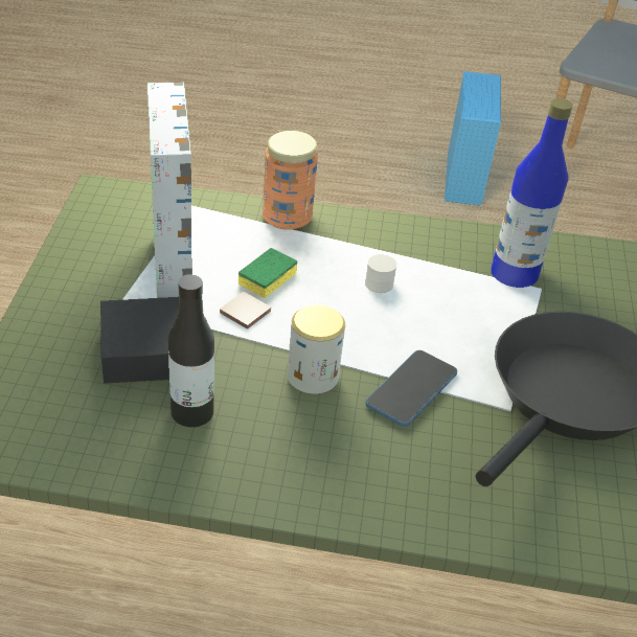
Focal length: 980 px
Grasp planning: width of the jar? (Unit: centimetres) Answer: 8 cm
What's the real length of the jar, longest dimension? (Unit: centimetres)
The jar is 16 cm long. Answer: 16 cm
